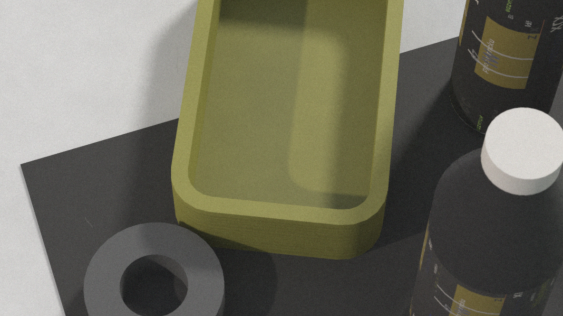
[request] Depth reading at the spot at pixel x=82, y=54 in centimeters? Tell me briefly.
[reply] 80.2 cm.
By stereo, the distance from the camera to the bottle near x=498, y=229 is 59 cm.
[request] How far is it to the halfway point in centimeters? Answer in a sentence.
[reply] That comes to 29.5 cm.
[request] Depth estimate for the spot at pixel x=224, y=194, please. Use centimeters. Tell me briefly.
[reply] 75.9 cm from the camera.
